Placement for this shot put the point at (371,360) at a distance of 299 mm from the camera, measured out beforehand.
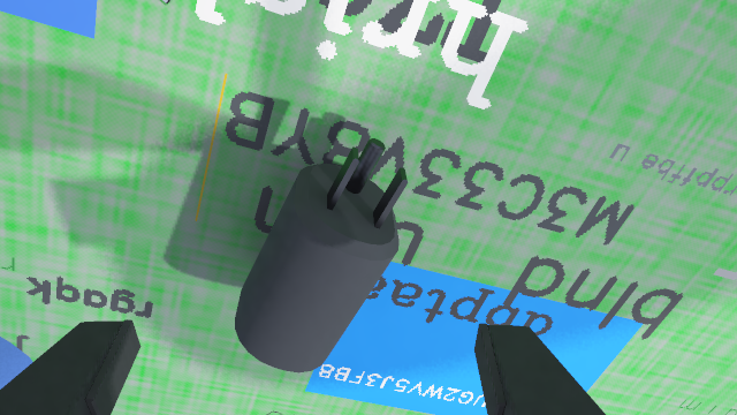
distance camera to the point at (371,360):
299 mm
